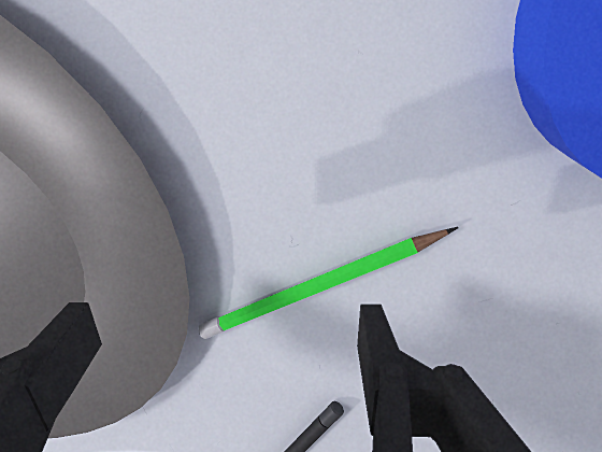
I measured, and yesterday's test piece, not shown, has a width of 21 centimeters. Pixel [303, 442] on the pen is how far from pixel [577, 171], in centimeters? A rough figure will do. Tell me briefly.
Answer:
roughly 20 centimeters
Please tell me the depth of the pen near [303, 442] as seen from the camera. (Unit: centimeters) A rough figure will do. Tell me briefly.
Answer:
About 24 centimeters.
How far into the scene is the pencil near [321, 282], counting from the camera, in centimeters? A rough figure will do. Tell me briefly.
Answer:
About 19 centimeters.
